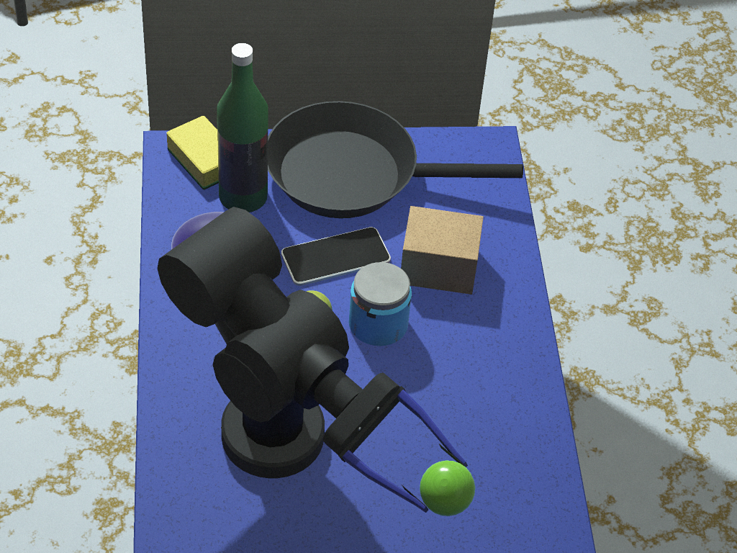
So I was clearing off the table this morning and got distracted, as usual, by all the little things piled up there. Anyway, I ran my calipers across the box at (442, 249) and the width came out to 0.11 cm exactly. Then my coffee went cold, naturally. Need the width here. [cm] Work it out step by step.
0.11 cm can't be right, so I'll go by the picture.
Depth ~ 239.2 cm
Endpoints: (404, 244), (478, 255)
Apparent size = sqrt((478 - 404)**2 + (255 - 244)**2) = 75 px
Focal length ~ 1630 px
Actual size = depth * apparent size / focal length = 239.2 * 75 / 1630 = 11.0 cm
